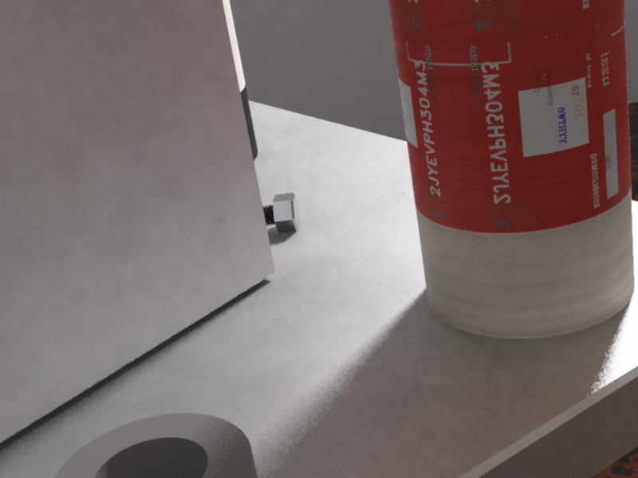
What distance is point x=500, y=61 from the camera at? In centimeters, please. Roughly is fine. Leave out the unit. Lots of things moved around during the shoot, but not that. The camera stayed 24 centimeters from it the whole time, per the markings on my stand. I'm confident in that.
24

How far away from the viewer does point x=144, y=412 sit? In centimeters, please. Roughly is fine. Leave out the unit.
27

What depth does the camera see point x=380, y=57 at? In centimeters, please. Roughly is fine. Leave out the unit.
238

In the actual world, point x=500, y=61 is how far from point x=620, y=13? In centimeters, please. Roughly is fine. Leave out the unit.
3

